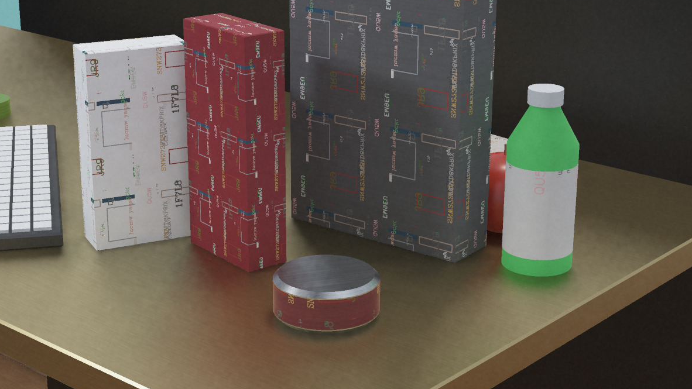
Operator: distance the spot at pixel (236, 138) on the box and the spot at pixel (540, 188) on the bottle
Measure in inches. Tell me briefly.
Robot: That's roughly 10.1 inches.
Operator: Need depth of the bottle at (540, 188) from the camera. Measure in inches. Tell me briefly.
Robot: I'd say 43.6 inches.
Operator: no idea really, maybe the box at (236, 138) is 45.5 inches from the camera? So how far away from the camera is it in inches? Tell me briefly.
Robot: It's 43.6 inches away.
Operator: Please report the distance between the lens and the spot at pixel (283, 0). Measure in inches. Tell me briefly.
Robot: I'd say 70.7 inches.
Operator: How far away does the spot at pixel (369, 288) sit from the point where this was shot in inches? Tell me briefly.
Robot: It's about 40.4 inches away.
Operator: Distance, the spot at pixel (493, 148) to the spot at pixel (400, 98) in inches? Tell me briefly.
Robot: My estimate is 12.3 inches.
